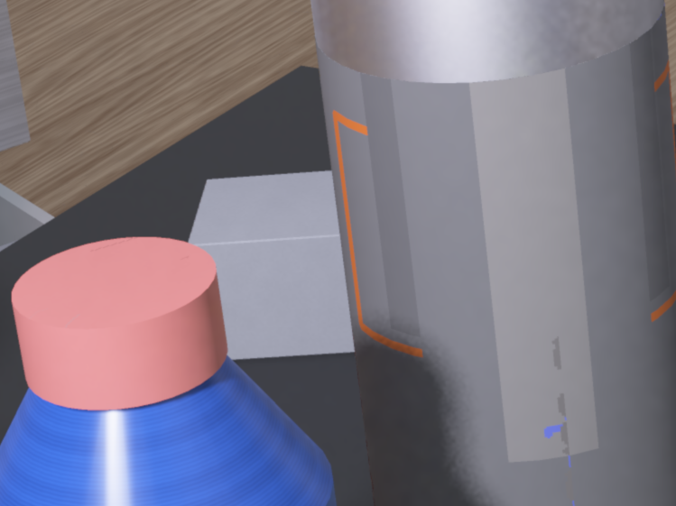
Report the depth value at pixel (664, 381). It's 21.1 inches away.
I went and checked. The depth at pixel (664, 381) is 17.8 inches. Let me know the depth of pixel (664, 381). It's 17.8 inches away.
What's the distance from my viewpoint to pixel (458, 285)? Depth: 17.1 inches.
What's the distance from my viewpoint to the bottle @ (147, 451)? The depth is 14.2 inches.
